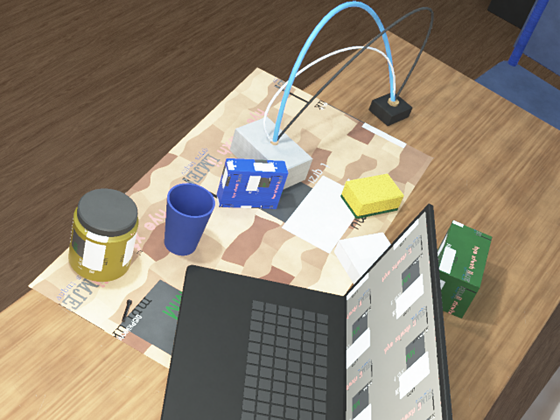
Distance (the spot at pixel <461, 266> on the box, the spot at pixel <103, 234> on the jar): 53cm
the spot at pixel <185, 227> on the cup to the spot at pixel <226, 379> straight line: 23cm
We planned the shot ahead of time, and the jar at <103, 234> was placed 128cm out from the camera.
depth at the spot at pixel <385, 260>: 134cm
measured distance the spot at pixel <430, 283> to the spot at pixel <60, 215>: 164cm
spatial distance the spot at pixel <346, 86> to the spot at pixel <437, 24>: 214cm
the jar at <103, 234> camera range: 128cm
